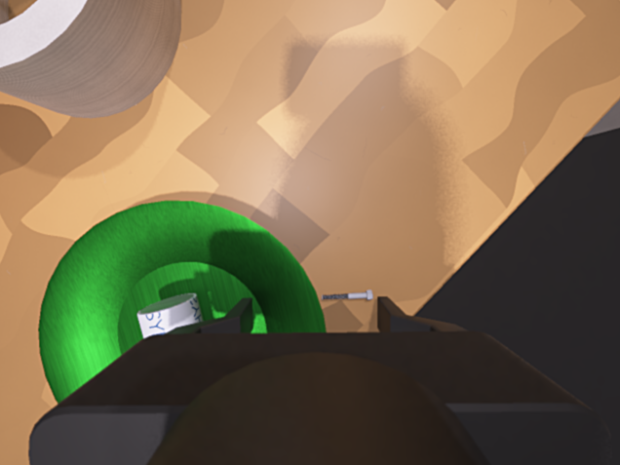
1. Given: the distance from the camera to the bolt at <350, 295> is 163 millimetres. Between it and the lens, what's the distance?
163 millimetres
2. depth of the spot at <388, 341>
85 millimetres
